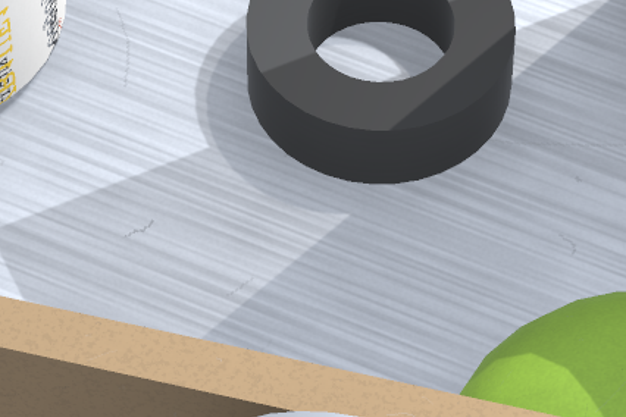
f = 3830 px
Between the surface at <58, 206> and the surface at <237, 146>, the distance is 4.2 centimetres.
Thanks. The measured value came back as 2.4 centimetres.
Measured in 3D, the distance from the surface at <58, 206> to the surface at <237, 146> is 2.4 centimetres.
